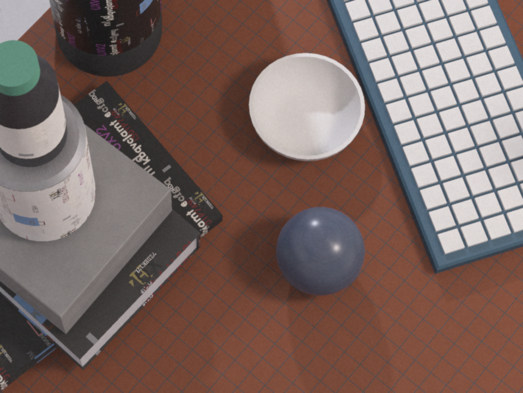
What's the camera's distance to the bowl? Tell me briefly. Approximately 46.1 in.
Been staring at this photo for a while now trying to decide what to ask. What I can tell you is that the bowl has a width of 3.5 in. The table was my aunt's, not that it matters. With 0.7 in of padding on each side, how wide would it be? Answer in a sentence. That would be 4.9 in.
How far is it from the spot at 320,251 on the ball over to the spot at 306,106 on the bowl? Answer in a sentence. I get 6.1 in.
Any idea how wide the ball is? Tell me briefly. 2.5 in wide.
